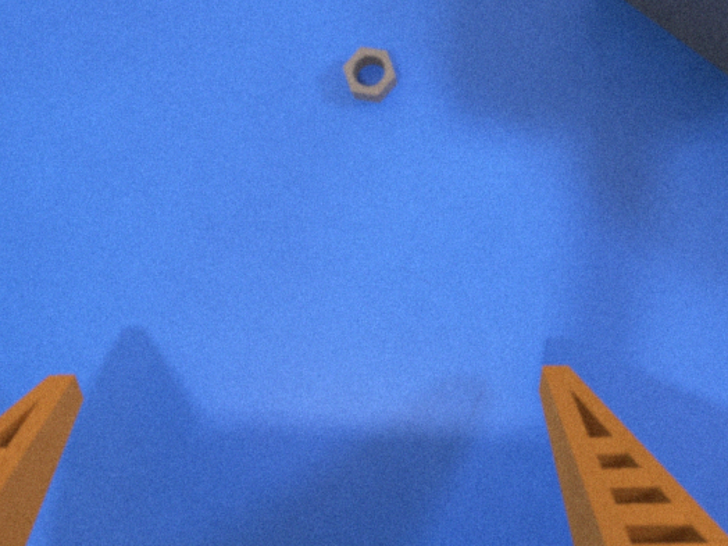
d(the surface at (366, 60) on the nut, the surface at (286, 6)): 2 cm
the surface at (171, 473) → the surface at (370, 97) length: 9 cm
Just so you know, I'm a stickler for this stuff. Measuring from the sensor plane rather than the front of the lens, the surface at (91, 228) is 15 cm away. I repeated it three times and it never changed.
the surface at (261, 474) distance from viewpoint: 14 cm
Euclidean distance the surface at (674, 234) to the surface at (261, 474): 9 cm
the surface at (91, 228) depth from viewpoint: 15 cm
